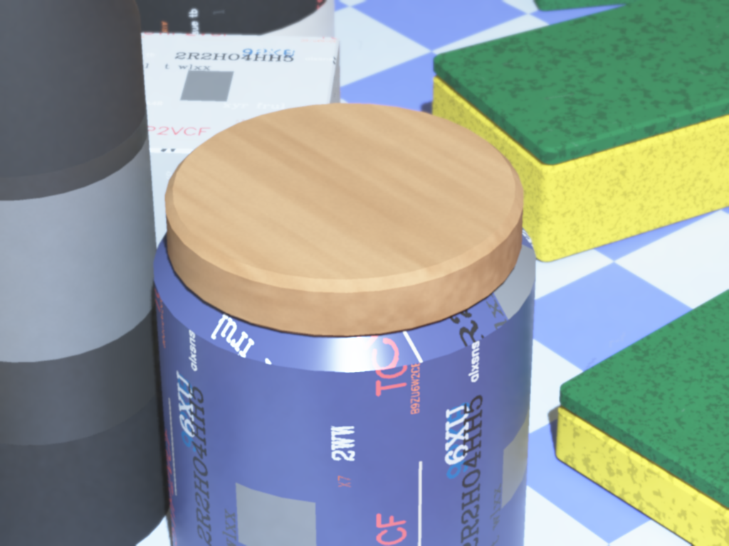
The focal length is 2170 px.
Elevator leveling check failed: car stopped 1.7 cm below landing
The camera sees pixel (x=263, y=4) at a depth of 70 cm.
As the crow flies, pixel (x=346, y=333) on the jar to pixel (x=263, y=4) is 25 cm.
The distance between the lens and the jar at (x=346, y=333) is 46 cm.
